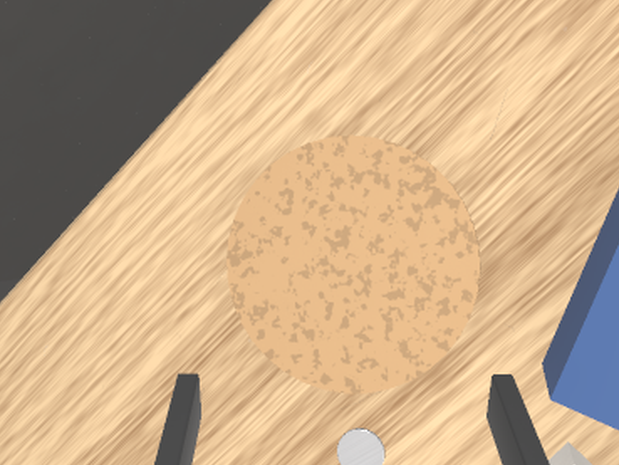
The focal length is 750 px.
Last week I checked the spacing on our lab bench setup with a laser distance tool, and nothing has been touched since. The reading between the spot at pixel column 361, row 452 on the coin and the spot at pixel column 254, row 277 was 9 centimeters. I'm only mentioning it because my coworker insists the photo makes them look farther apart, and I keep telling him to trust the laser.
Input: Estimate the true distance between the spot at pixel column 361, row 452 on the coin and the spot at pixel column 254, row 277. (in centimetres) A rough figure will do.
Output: 9
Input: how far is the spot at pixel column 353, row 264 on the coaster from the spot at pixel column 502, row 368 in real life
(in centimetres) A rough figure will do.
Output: 8
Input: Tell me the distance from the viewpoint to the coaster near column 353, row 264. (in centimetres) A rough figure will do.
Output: 32
